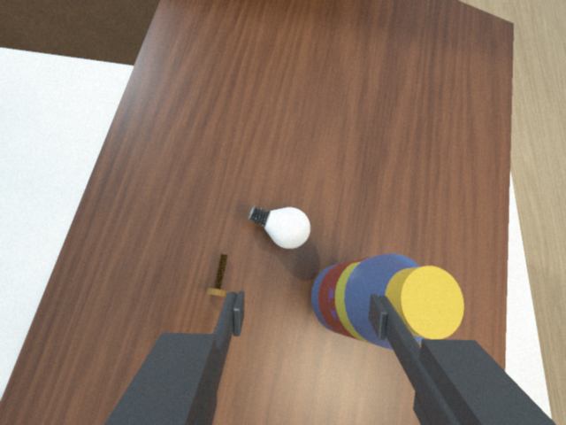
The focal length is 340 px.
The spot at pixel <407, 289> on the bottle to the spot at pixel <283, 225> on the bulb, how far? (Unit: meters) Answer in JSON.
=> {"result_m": 0.089}
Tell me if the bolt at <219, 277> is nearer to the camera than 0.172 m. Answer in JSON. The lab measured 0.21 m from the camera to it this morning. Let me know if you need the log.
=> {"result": false}
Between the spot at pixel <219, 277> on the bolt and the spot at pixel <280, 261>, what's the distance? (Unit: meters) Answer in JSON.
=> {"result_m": 0.043}
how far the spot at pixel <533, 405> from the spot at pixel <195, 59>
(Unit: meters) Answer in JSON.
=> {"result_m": 0.263}
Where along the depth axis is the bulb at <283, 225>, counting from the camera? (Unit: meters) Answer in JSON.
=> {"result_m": 0.209}
